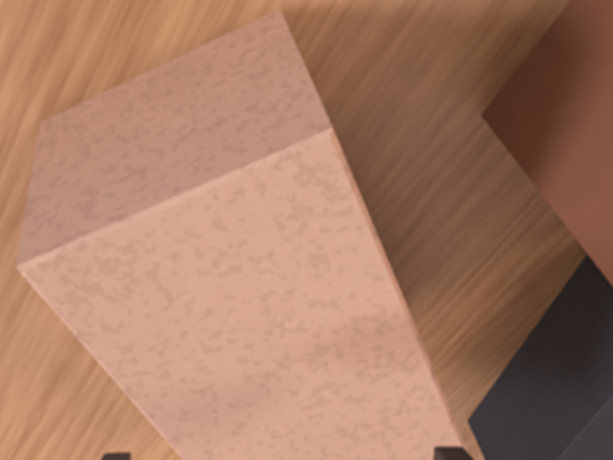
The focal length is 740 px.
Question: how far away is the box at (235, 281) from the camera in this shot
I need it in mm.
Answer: 123 mm

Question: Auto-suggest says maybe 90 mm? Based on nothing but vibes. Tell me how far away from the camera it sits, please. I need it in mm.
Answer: 123 mm

